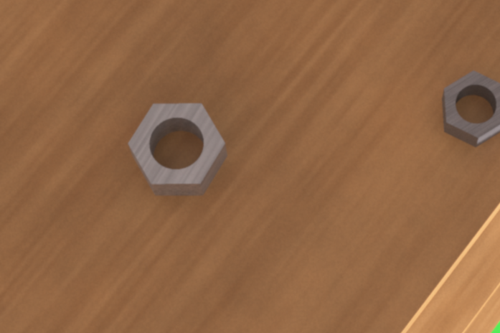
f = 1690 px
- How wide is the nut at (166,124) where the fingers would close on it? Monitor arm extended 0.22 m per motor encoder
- I'd put it at 0.026 m.
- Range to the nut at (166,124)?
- 0.522 m.
